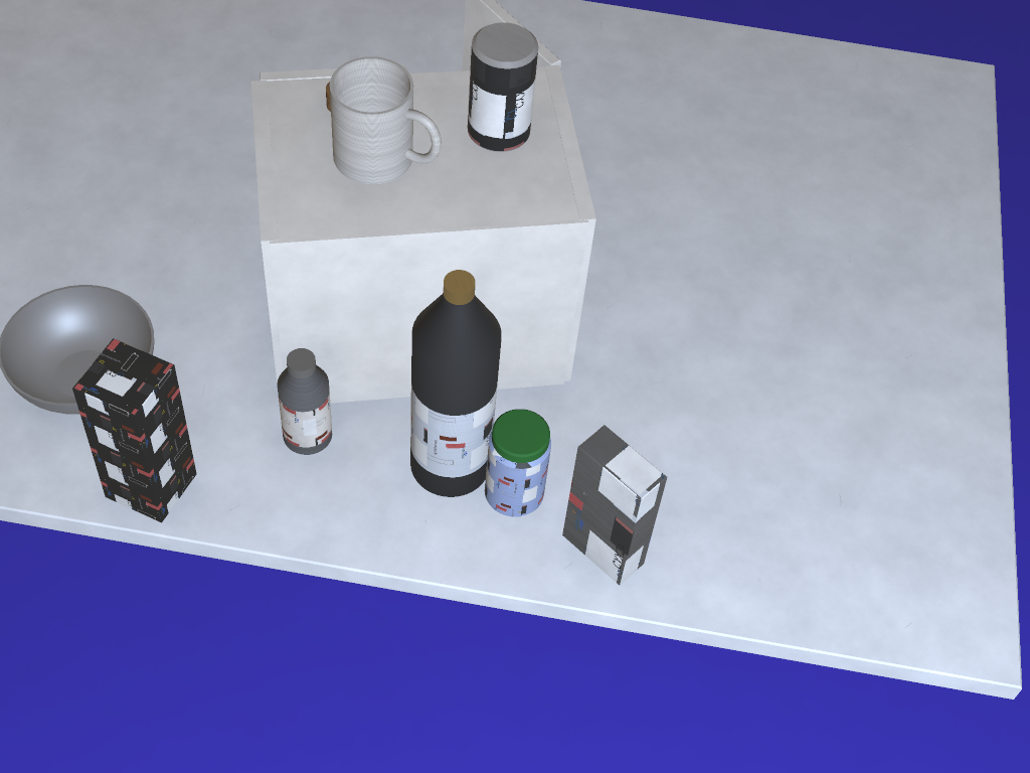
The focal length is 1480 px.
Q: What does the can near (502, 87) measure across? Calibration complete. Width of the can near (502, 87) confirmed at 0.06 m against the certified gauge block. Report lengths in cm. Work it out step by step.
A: True size = 6.0 cm (given)
No estimate is needed, so the answer is 6.0 cm.
